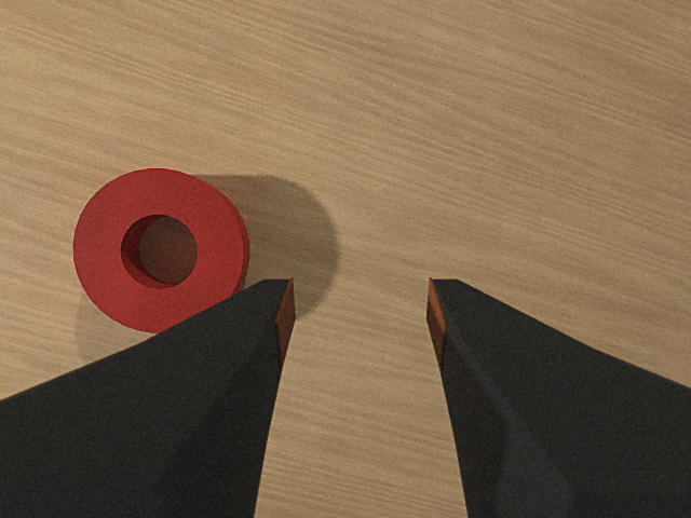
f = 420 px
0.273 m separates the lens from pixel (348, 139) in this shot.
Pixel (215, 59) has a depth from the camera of 0.264 m.
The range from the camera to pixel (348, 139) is 0.273 m.
